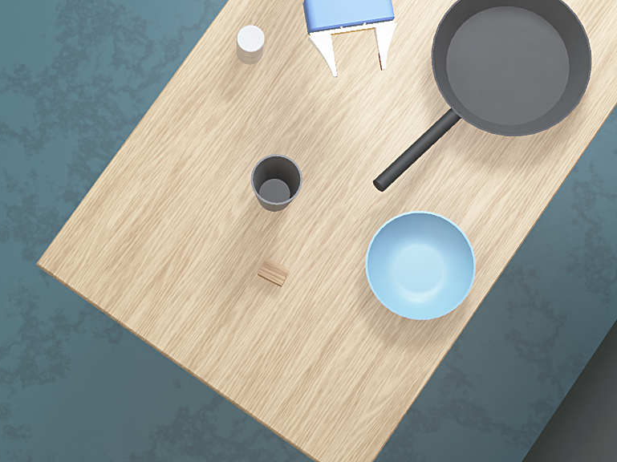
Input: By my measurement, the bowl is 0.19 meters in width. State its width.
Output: For the bowl, the width is 0.19 meters.
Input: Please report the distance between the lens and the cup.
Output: The cup sits 3.67 meters from the camera.
